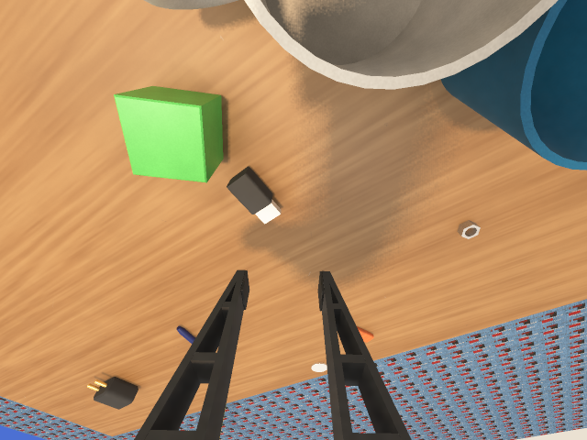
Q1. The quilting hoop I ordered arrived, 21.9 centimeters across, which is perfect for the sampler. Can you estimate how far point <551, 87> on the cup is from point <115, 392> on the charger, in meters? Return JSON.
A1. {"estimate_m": 0.521}

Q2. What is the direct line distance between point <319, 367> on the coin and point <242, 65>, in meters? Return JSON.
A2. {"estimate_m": 0.343}

